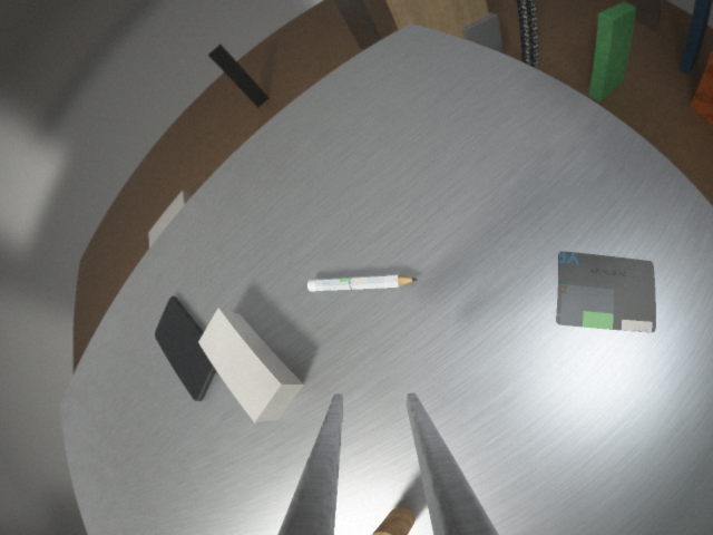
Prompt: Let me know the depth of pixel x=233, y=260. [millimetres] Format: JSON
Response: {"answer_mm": 312}

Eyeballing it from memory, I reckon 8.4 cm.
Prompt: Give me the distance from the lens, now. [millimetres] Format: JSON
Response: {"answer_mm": 312}

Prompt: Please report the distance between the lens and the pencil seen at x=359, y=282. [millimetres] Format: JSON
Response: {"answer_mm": 226}

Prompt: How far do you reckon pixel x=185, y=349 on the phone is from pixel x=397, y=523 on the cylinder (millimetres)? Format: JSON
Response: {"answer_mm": 281}

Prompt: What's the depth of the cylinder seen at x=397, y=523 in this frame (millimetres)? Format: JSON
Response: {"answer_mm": 137}

